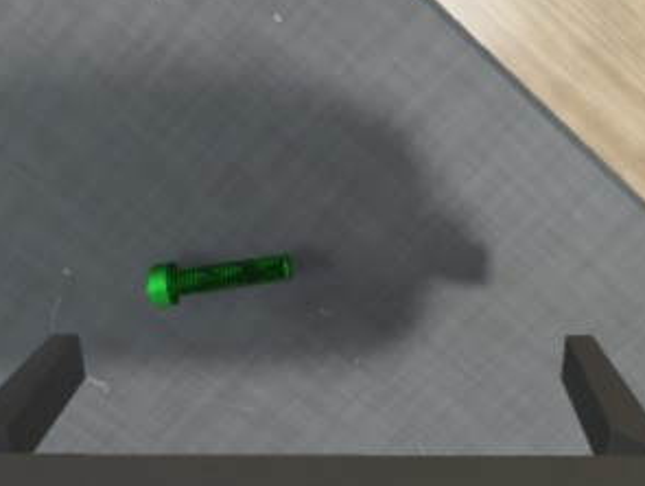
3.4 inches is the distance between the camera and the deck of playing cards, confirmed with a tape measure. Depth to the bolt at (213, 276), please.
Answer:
5.4 inches
